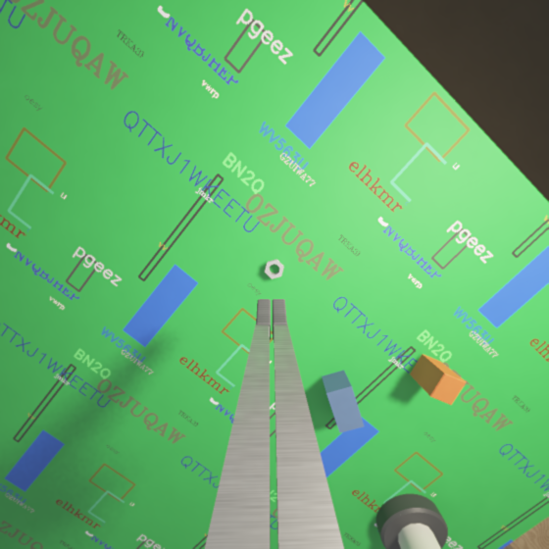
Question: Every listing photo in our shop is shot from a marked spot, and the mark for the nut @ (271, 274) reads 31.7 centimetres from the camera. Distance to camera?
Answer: 31.7 centimetres.

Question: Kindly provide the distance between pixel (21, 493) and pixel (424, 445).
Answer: 70 centimetres

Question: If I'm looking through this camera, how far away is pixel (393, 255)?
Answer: That's 32.1 centimetres.

